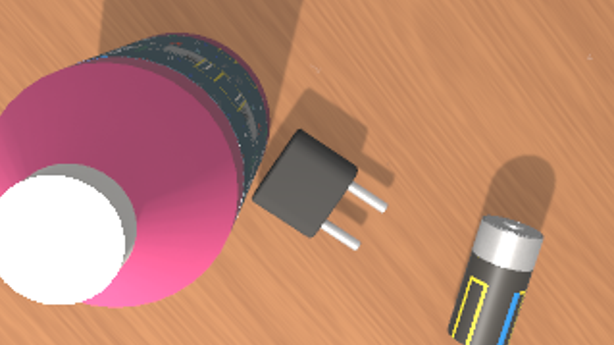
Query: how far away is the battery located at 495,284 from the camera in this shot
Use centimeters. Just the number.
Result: 36.5
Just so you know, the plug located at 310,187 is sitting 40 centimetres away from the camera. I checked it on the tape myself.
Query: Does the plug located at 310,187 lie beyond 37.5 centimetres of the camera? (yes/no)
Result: yes
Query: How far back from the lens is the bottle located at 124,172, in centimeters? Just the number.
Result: 25.8
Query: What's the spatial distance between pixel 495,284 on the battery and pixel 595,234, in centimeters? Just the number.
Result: 5.9
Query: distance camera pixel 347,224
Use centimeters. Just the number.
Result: 42.3
